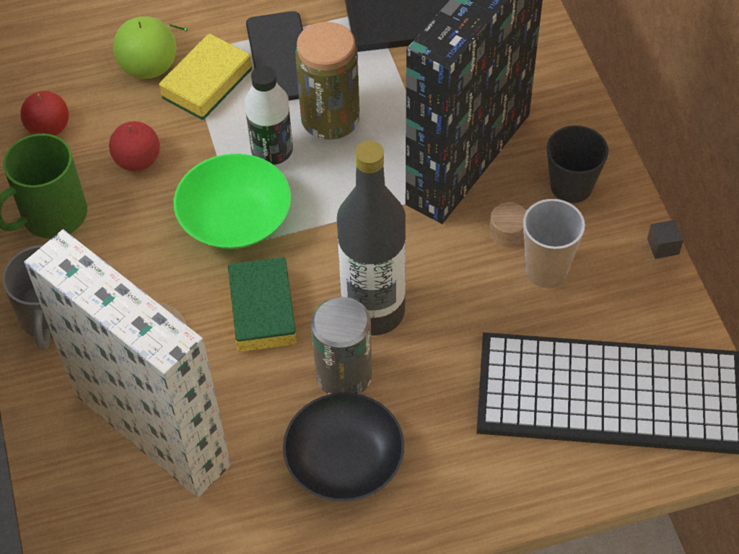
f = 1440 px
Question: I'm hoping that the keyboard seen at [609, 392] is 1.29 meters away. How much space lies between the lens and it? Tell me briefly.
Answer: The keyboard seen at [609, 392] has a depth from the camera of 1.65 meters.

